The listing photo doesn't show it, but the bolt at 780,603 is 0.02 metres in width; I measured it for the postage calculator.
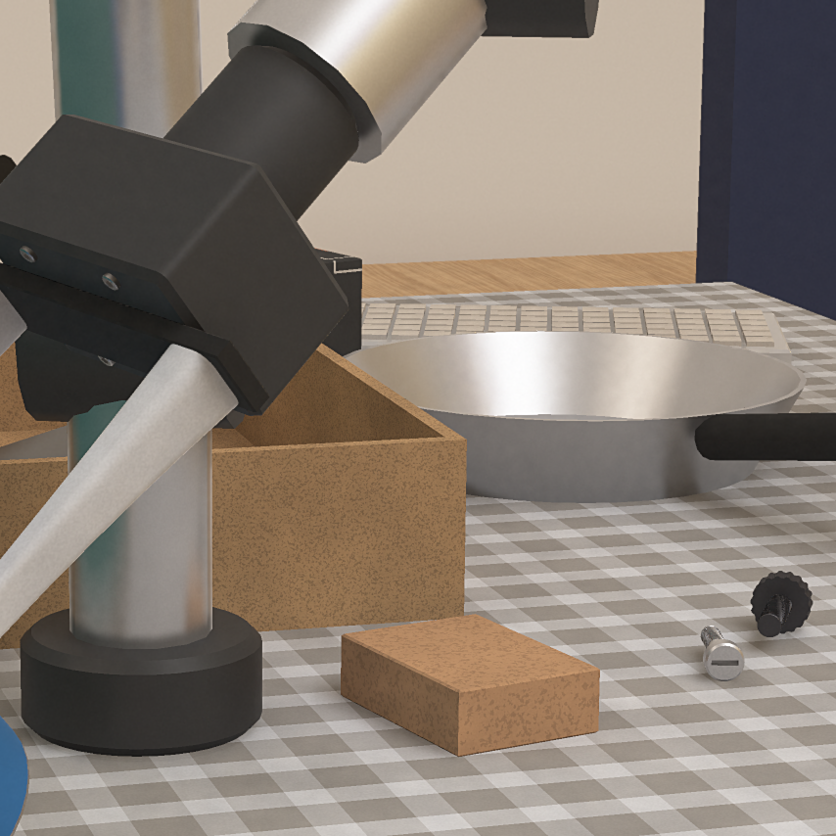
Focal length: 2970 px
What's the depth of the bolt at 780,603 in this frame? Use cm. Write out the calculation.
True size = 2.0 cm (from the question)
Endpoints: (751, 610), (811, 594)
Size in the image = sqrt((811 - 751)^2 + (610 - 594)^2) = 62 px
Distance from the camera = focal length * true size / size in the image = 2970 * 2.0 / 62 = 95.8 cm
